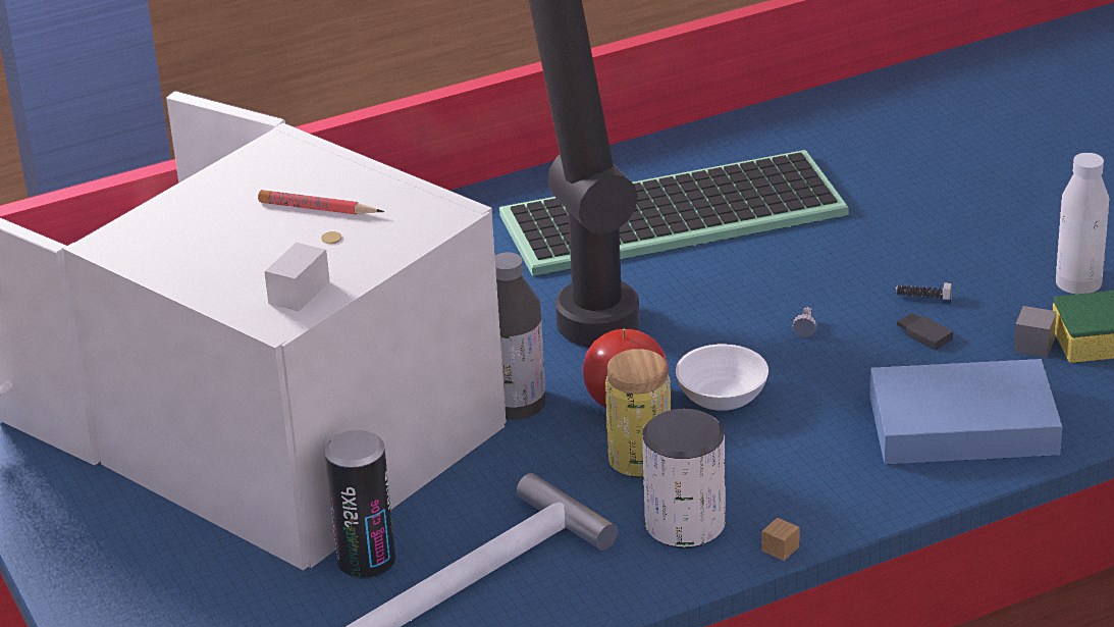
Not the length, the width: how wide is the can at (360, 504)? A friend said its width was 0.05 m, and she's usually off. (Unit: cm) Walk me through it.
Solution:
Depth ≈ 236.8 cm
Edge pixels: (331, 507), (390, 501)
Apparent span = √((390 − 331)² + (507 − 501)²) = 59 px
Focal length ≈ 2660 px
Physical span = depth × apparent span / focal length = 236.8 × 59 / 2660 = 5.3 cm
